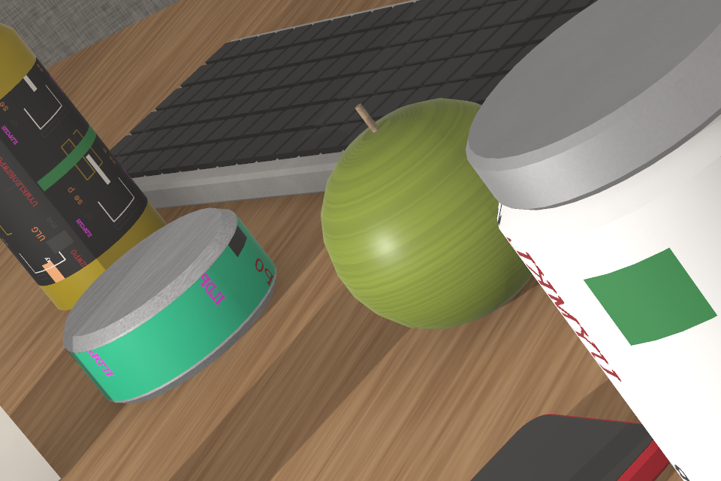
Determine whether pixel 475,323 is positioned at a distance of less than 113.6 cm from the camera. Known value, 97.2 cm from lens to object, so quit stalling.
yes
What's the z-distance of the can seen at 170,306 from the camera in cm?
111 cm
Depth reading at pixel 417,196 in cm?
92.4 cm
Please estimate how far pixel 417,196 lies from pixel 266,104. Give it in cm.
43.6 cm
